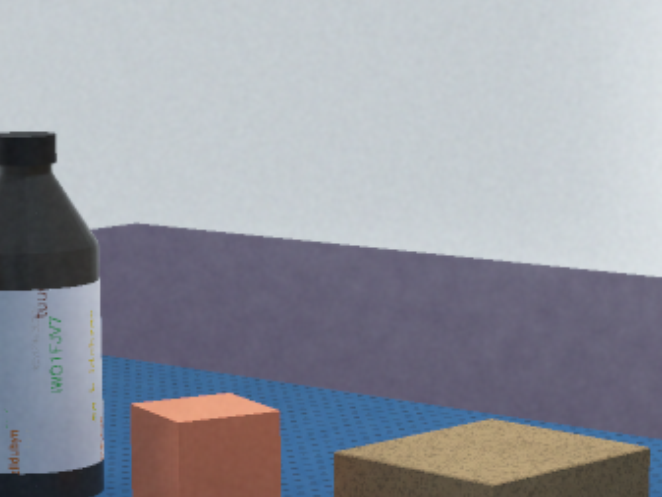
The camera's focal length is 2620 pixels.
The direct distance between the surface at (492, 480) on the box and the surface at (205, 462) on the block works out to 12.5 cm.
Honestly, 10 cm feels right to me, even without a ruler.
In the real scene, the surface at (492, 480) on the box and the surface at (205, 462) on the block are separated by 12.5 cm, point to point.
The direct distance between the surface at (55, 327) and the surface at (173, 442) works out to 9 cm.
